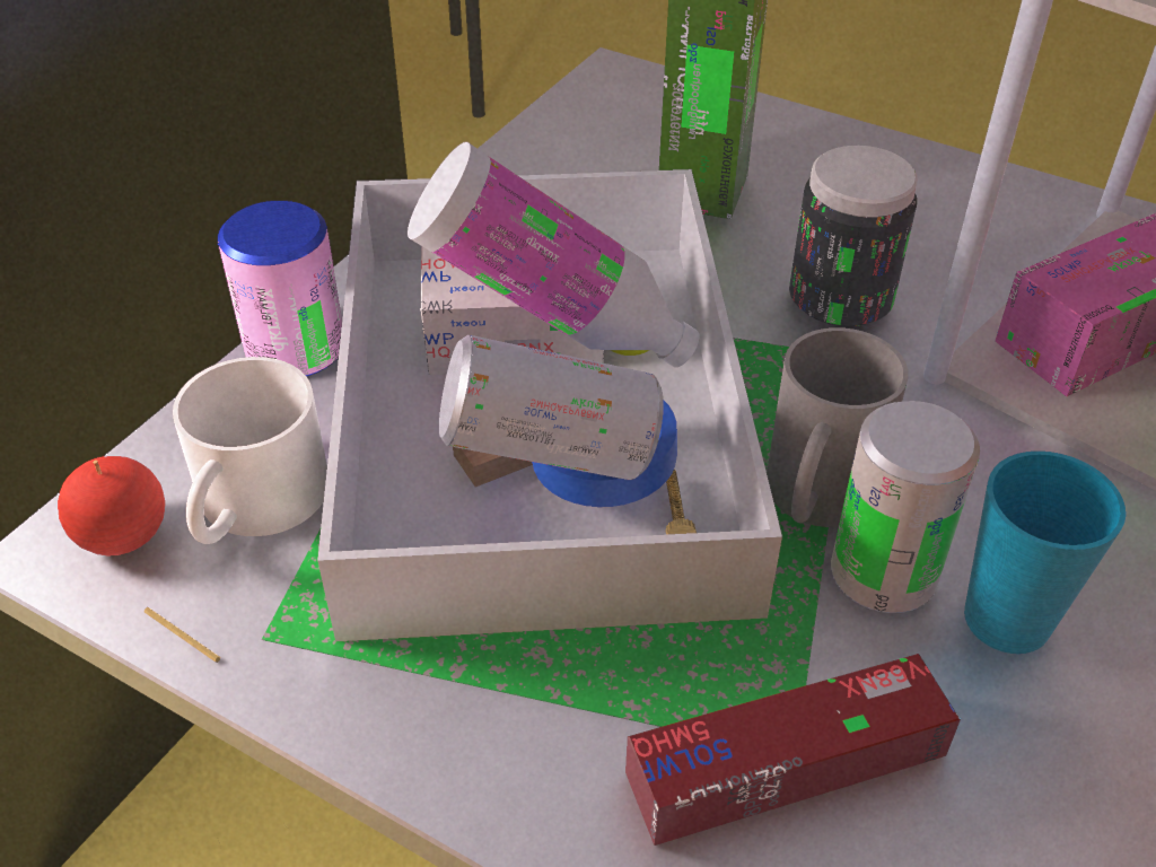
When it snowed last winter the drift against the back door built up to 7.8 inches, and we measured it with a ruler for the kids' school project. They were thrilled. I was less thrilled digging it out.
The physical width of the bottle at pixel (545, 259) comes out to 2.7 inches.
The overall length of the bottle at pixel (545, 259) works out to 8.2 inches.
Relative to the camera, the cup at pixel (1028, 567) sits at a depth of 26.5 inches.
